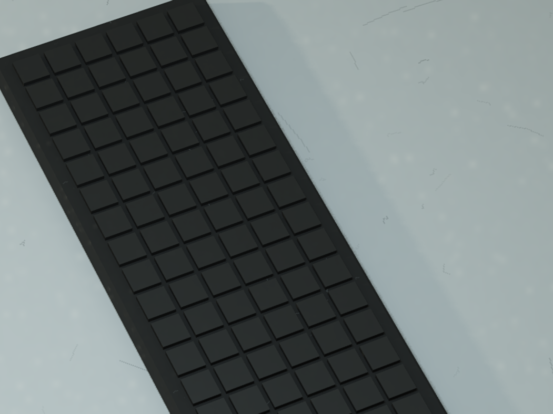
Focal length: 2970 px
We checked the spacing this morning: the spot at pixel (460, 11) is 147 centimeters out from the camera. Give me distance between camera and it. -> 147 centimeters
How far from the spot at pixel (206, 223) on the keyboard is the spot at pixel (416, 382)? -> 13 centimeters
